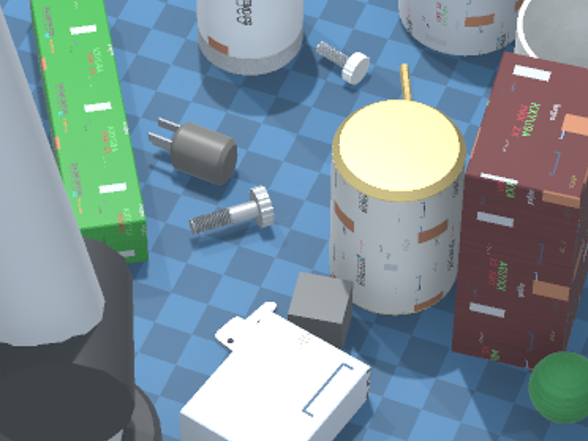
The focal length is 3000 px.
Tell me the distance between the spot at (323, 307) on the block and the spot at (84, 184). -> 0.5ft
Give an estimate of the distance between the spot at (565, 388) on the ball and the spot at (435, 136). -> 0.5ft
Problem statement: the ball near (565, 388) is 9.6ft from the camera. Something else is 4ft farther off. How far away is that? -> 13.6ft
